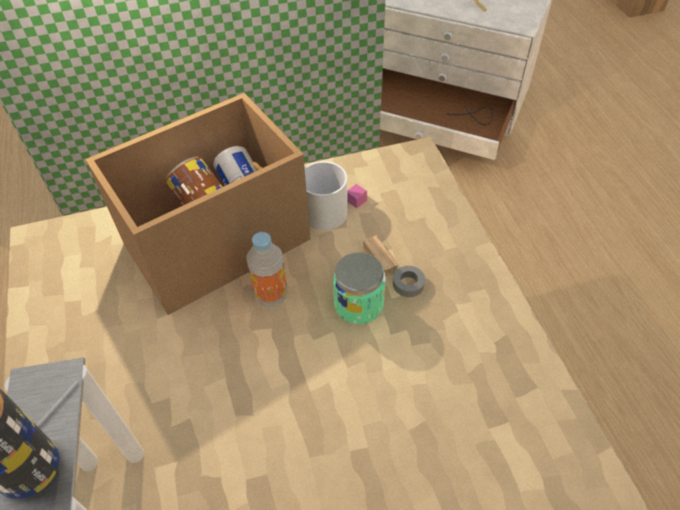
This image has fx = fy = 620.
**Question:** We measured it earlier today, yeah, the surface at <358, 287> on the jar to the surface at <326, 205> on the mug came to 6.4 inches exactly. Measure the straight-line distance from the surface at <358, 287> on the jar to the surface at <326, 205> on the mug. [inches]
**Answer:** 6.4 inches.

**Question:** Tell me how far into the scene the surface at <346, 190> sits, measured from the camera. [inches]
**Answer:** 34.3 inches.

